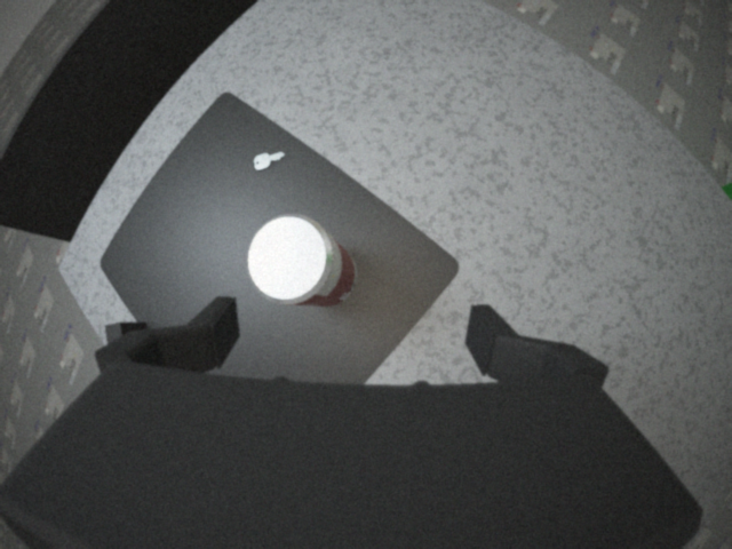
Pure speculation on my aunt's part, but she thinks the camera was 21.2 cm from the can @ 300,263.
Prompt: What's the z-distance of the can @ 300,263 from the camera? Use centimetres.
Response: 23.7

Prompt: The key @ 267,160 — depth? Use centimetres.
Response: 37.9

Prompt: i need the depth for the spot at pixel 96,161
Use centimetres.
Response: 48.8

